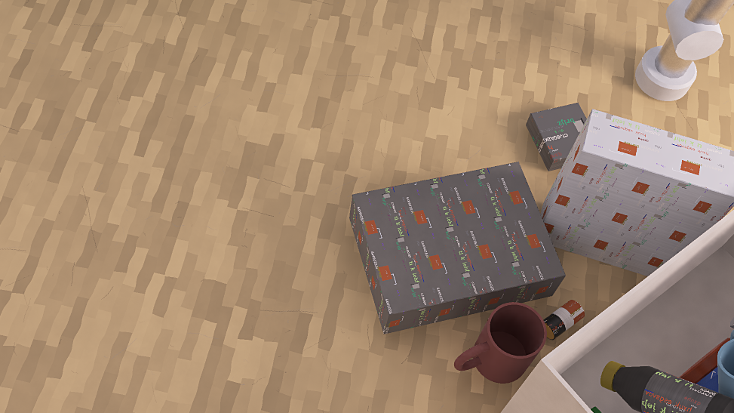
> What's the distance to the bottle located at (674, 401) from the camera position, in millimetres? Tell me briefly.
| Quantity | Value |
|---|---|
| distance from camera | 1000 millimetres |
The answer is 1000 millimetres.
